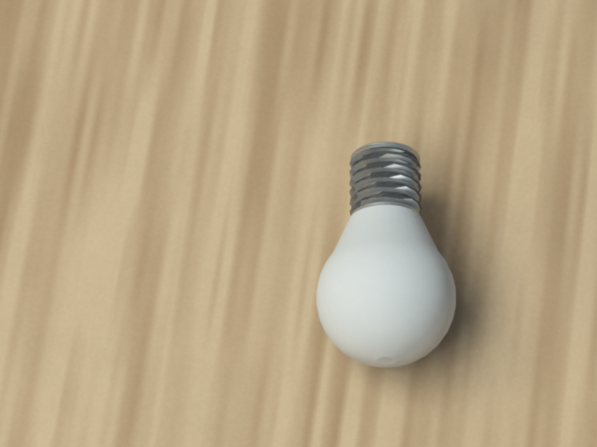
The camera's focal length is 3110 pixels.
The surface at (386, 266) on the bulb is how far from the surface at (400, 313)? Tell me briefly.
Close to 0.4 inches.
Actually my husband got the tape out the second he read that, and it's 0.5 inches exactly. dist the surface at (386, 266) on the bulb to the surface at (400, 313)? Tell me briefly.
0.5 inches
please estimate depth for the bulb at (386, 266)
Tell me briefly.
Depth: 31.1 inches.
